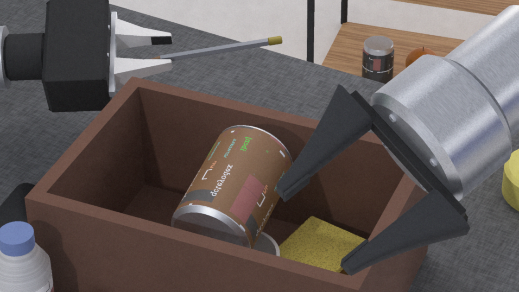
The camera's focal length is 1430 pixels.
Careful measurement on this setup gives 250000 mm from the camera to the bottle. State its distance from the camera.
I think there's been a mix-up: it looks like 1181 mm, not 250000 mm.

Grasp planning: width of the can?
About 72 mm

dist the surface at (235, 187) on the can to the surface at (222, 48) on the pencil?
About 244 mm

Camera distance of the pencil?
About 1425 mm

